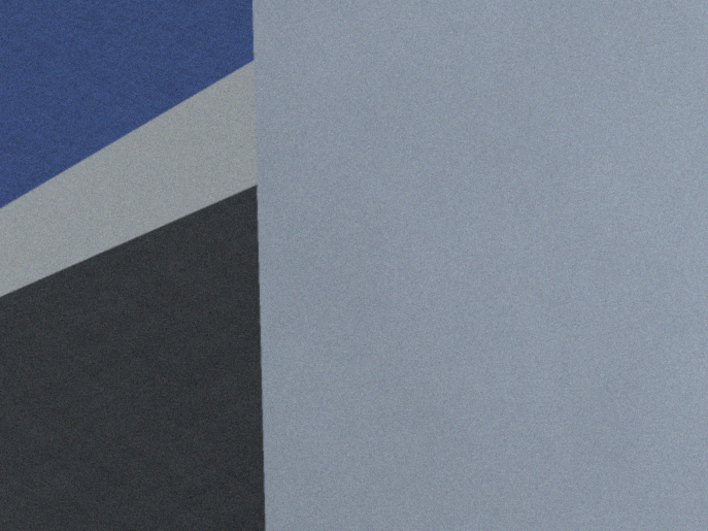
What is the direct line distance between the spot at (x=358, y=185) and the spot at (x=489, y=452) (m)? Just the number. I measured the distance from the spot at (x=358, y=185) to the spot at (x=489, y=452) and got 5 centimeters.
0.05
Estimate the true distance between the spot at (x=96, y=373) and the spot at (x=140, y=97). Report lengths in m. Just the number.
2.251
